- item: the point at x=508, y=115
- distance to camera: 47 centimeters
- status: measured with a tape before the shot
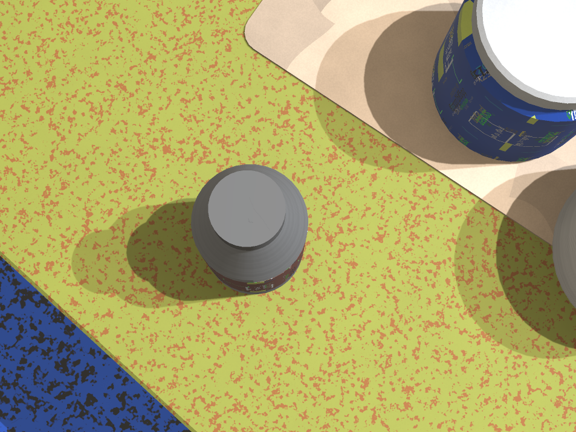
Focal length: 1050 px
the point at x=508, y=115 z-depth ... 47 centimeters
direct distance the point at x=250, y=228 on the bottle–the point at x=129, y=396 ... 78 centimeters
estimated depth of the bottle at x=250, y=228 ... 42 centimeters
